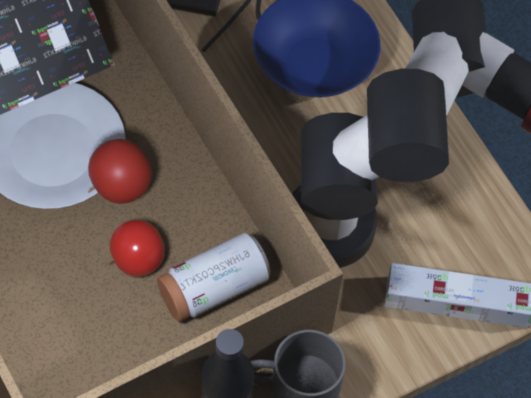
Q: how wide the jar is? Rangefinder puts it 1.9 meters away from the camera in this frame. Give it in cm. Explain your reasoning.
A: Depth = 190.0 cm (given)
Edges: (202, 253), (226, 301)
Size in pixels = √((226 − 202)² + (301 − 253)²) = 54 px
Focal length ≈ 1570 px
Real size = depth × size in pixels / focal length = 190.0 × 54 / 1570 = 6.5 cm
